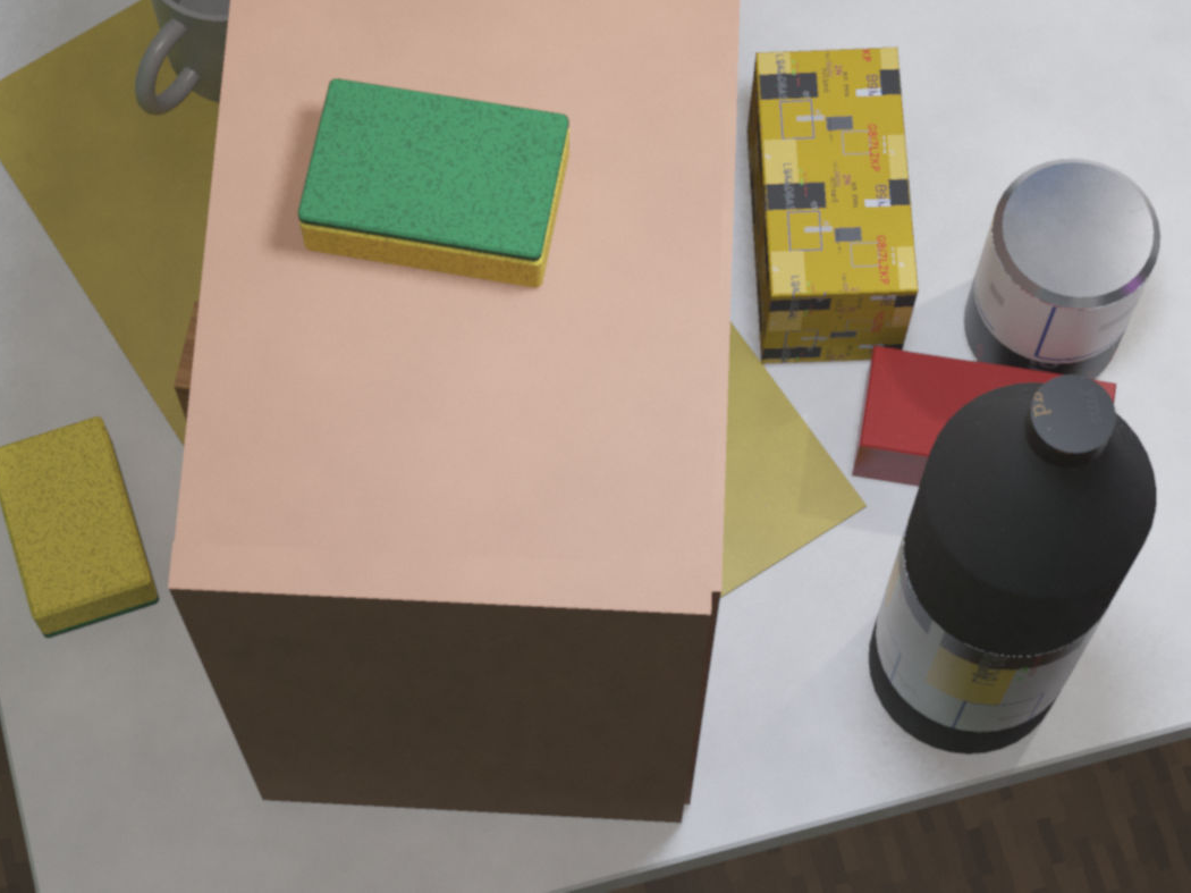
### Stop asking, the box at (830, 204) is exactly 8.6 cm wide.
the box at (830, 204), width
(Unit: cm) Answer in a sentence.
Edge to edge, the box at (830, 204) spans 8.6 cm.

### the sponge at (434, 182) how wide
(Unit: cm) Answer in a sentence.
The sponge at (434, 182) has a width of 7.6 cm.

